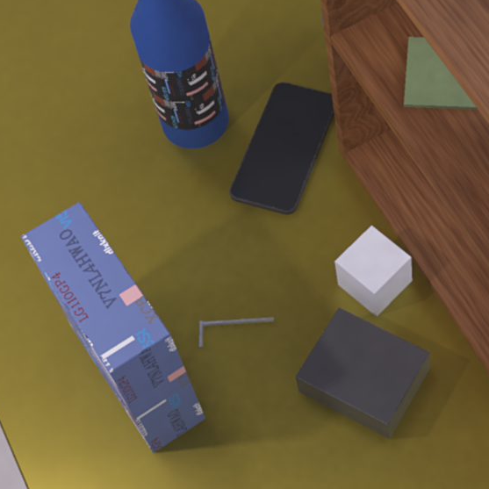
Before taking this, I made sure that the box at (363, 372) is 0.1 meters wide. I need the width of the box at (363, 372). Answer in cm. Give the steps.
Actual span ≈ 10.0 cm (your figure)
No estimate is needed, so the answer is 10.0 cm.
